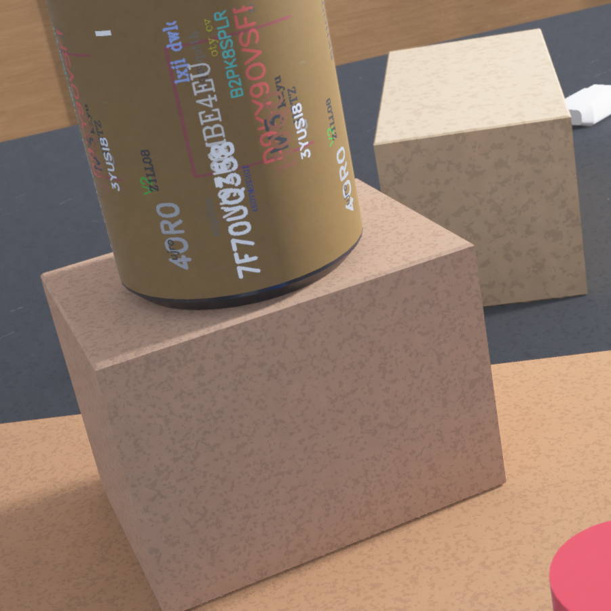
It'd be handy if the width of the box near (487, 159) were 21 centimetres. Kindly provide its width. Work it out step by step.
Depth: about 52.2 cm
Endpoints: (380, 183), (574, 160)
Size in pixels = sqrt((574 - 380)^2 + (183 - 160)^2) = 195 px
Focal length: about 1200 px
True size = depth * size in pixels / focal length = 52.2 * 195 / 1200 = 8.5 cm
